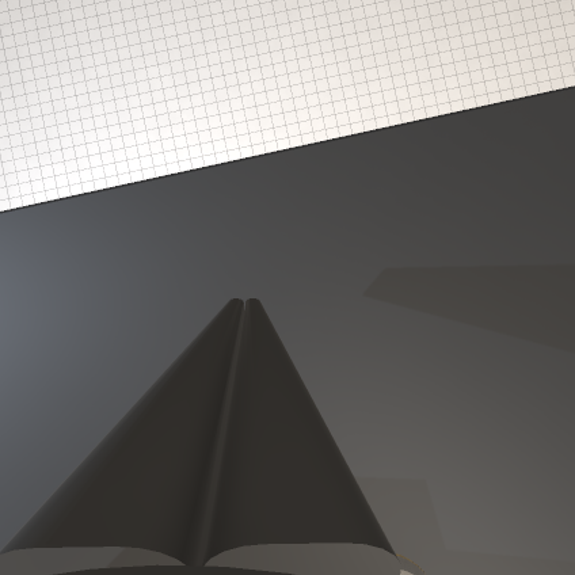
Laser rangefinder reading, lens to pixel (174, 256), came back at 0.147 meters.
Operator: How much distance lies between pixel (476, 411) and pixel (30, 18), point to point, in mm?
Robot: around 1415 mm
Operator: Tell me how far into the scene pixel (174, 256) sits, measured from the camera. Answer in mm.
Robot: 147 mm
